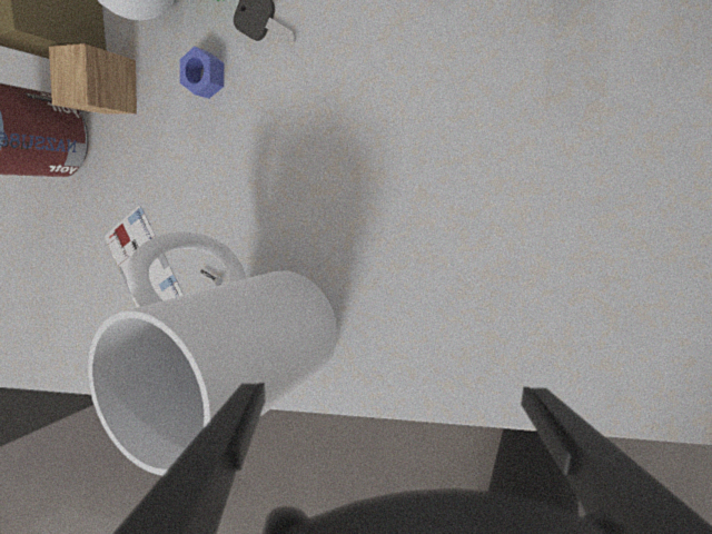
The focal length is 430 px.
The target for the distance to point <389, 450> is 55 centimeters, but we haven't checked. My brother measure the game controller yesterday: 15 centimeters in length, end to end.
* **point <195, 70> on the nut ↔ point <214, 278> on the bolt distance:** 14 centimeters.
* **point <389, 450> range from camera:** 64 centimeters.
